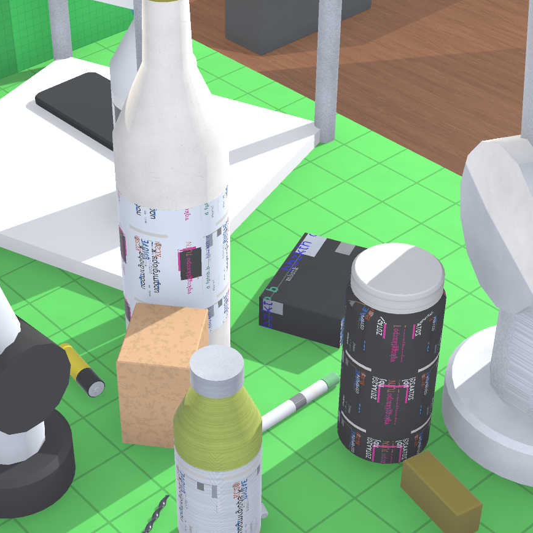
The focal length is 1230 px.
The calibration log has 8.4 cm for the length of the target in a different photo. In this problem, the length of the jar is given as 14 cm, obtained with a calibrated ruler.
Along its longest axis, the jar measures 14 cm.
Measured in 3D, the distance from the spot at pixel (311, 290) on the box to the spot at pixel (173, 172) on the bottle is 18.1 cm.
